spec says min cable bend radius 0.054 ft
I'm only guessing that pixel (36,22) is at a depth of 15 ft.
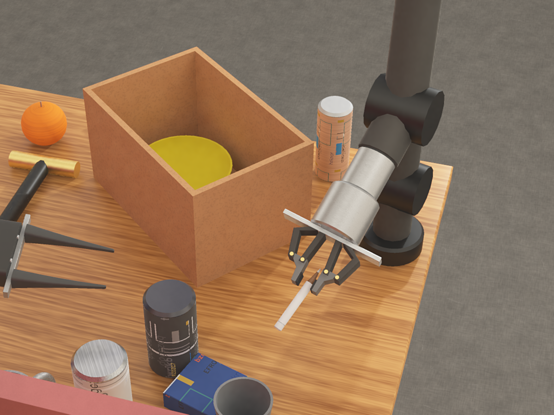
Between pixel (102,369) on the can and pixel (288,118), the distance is 7 ft.
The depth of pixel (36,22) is 13 ft.
